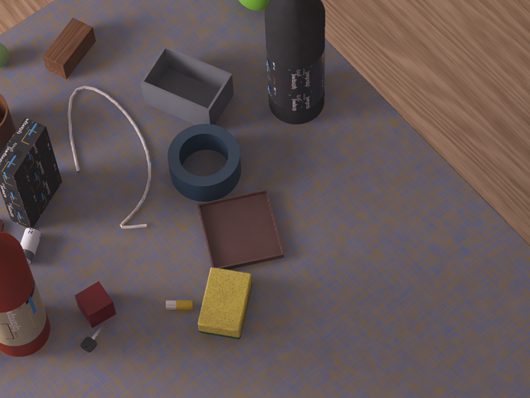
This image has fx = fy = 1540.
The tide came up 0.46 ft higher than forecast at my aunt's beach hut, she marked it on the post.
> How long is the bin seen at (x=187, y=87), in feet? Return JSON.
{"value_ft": 0.4}
